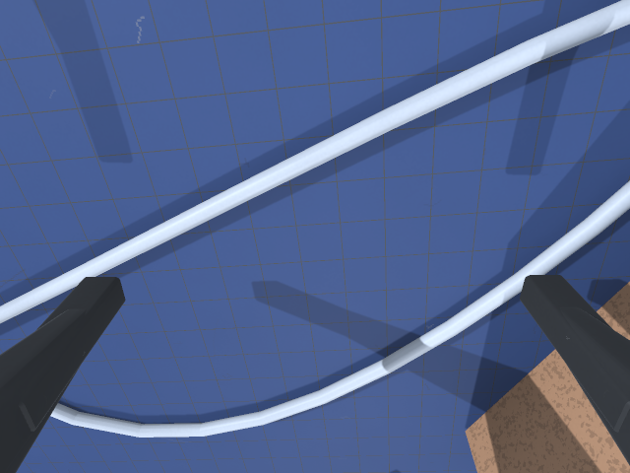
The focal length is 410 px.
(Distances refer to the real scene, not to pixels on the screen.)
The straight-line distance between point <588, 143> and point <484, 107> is 3 cm.
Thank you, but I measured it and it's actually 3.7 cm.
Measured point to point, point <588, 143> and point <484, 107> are 3.7 cm apart.
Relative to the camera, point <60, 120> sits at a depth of 13.6 cm.
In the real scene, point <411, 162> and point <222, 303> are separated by 9.6 cm, point to point.
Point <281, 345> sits 18.6 cm from the camera.
